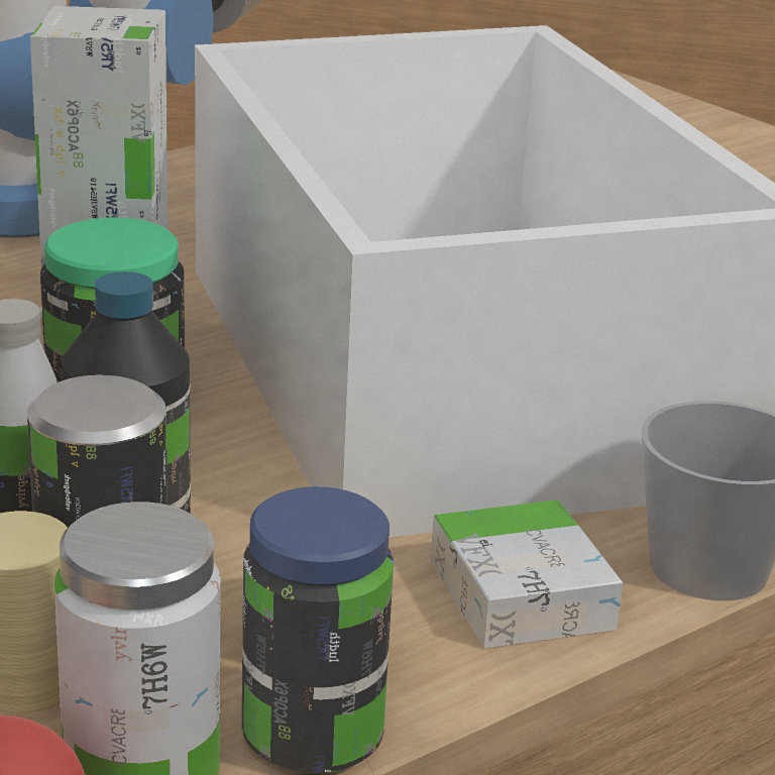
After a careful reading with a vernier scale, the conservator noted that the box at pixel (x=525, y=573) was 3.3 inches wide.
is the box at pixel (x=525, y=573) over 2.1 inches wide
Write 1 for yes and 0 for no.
1
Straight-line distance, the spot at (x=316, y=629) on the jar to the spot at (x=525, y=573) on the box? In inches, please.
about 6.9 inches
